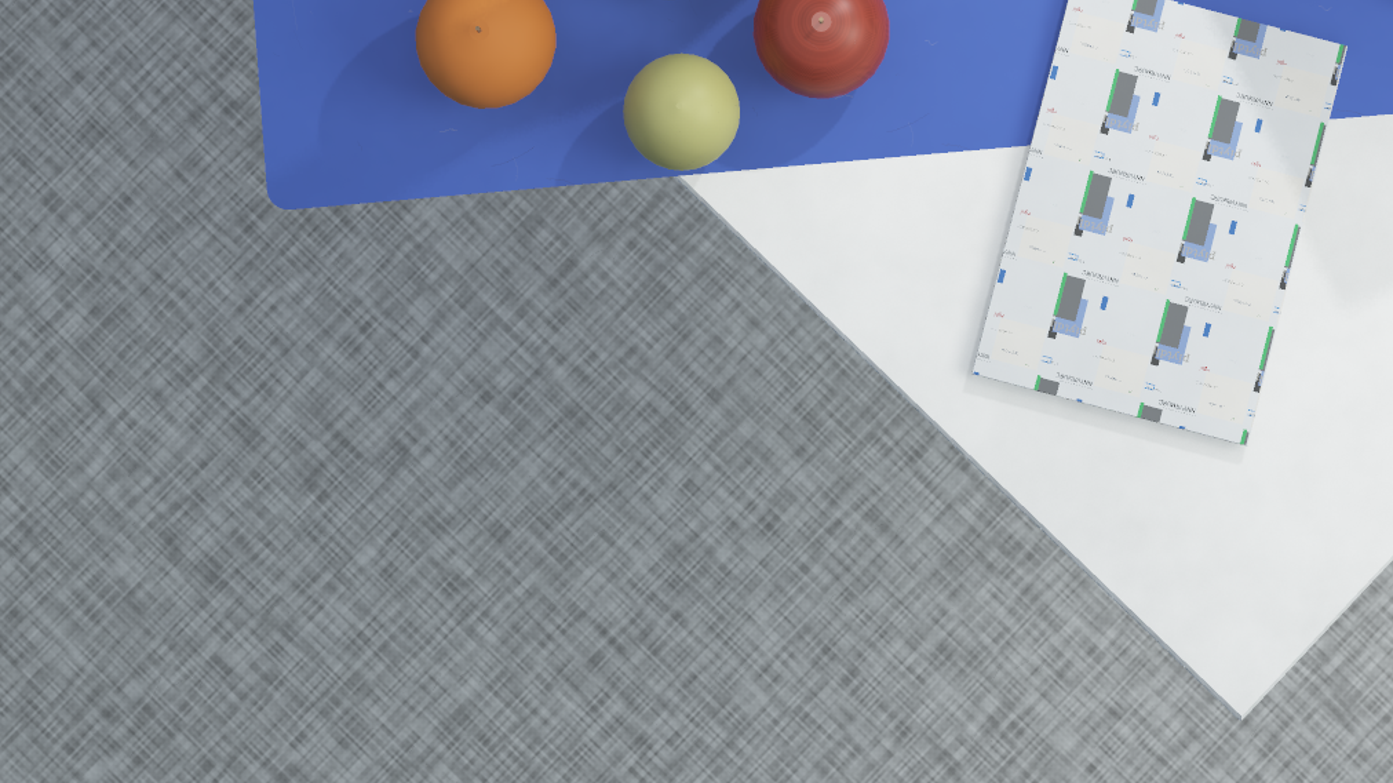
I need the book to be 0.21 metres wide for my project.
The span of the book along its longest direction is 0.24 metres.
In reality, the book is 0.16 metres wide.
